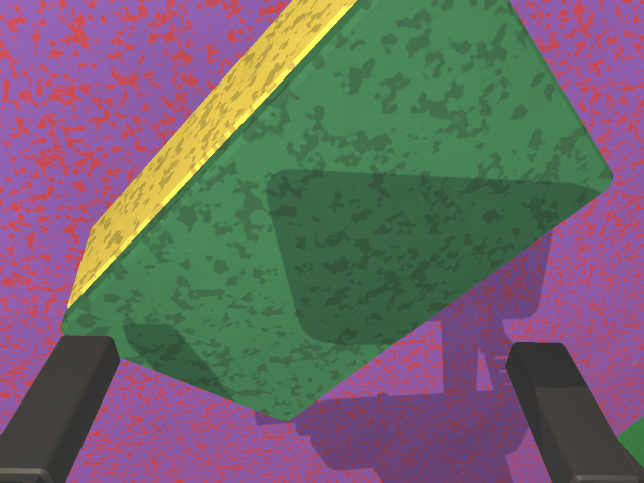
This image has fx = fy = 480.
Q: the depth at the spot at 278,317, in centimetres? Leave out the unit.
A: 11.8
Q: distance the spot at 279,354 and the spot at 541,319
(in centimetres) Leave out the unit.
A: 13.4
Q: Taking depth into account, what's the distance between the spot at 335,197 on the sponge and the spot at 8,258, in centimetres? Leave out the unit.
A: 10.3
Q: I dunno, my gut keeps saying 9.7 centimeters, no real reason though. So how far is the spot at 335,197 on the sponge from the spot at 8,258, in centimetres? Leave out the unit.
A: 10.3
